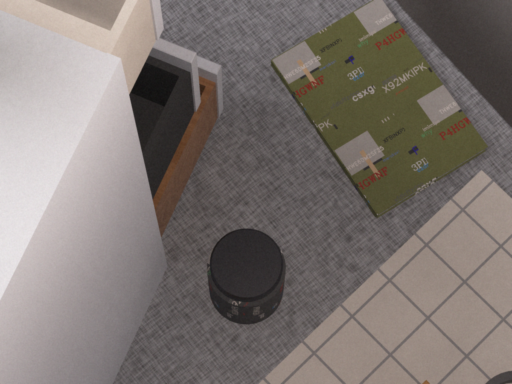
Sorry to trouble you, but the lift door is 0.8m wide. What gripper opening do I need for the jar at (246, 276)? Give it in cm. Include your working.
Distance: about 143.3 cm
Endpoints: (208, 276), (284, 276)
Size in the image = 284 - 208 = 76 px
Focal length: about 1370 px
Real size = distance * size in the image / focal length = 143.3 * 76 / 1370 = 7.9 cm
